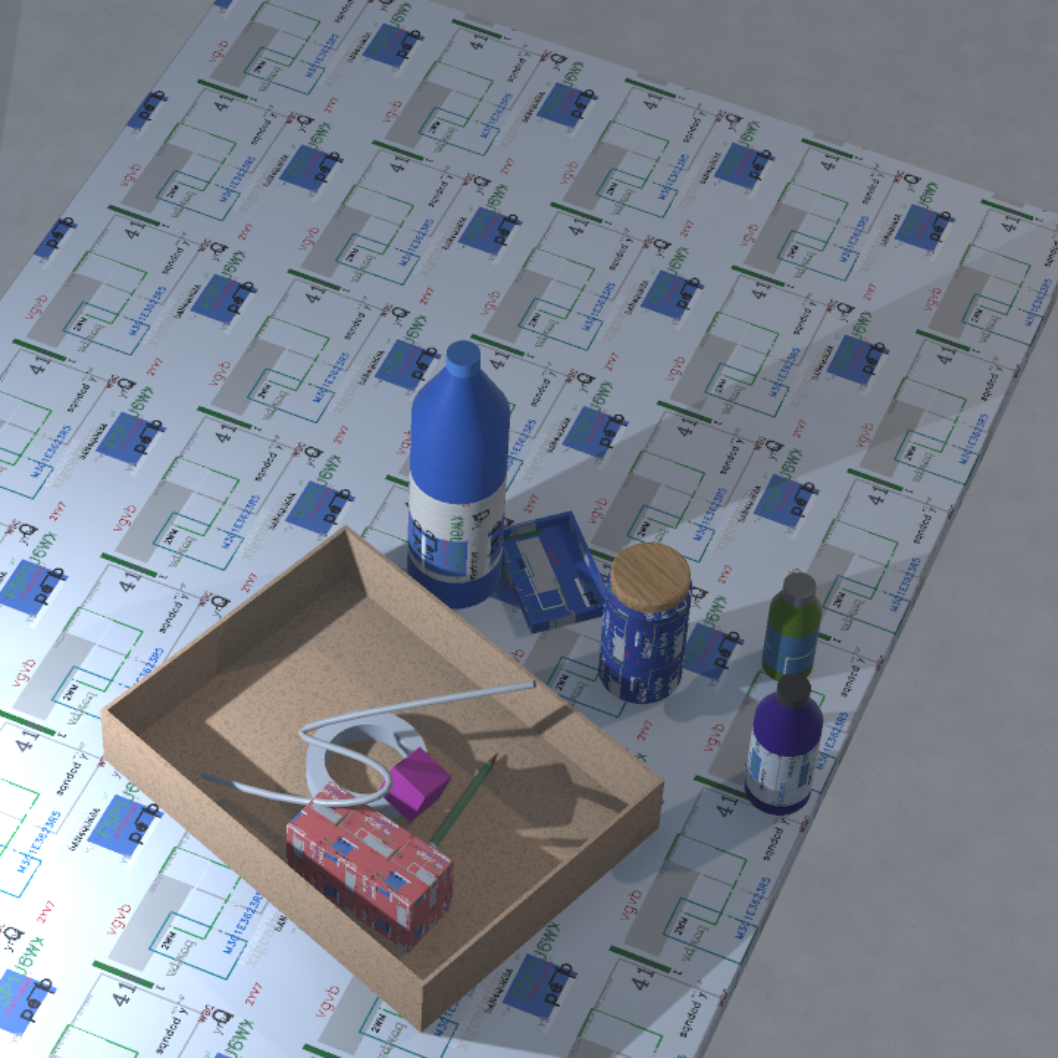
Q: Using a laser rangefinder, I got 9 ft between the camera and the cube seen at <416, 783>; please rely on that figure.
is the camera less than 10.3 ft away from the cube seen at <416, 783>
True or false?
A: True
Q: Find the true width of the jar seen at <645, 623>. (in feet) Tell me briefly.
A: 0.2 ft wide.
